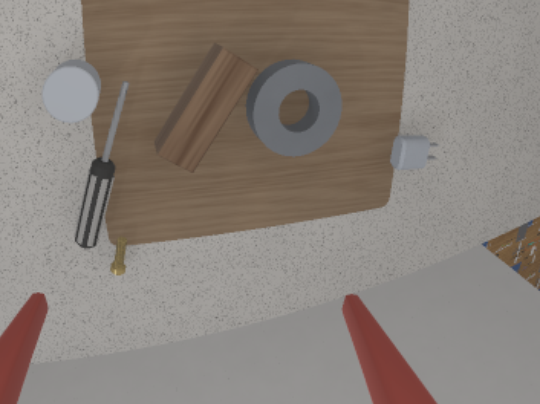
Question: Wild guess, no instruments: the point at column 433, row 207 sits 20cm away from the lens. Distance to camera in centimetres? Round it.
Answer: about 42cm

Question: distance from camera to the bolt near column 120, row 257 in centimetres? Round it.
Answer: about 32cm

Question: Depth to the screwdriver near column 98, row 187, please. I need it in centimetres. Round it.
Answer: about 28cm

